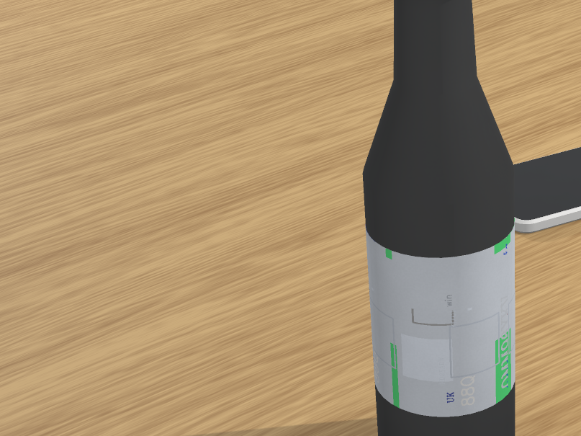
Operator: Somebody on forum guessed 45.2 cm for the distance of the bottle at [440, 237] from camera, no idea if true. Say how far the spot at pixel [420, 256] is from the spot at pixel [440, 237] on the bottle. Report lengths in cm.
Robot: My estimate is 1.2 cm.
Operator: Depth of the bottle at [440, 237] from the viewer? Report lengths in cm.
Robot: It's about 55.5 cm away.
